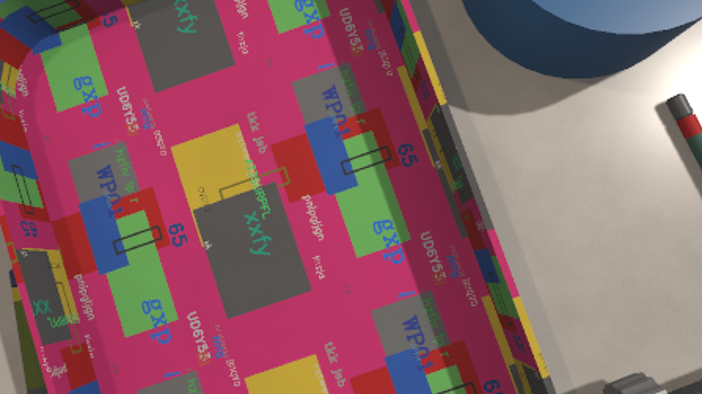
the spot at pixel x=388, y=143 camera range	25 centimetres.
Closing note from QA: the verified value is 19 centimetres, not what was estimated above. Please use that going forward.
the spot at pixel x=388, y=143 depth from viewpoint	19 centimetres.
